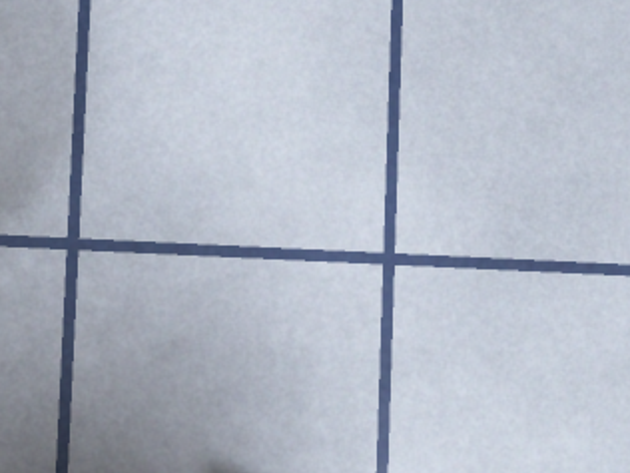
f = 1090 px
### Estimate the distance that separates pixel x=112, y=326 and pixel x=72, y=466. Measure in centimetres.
2.6 cm.

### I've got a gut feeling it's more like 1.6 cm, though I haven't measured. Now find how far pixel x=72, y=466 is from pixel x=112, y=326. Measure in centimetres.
2.6 cm.

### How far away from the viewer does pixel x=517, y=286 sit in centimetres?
21.1 cm.

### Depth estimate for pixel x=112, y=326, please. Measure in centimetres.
19.6 cm.

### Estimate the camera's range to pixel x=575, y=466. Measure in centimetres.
21.1 cm.

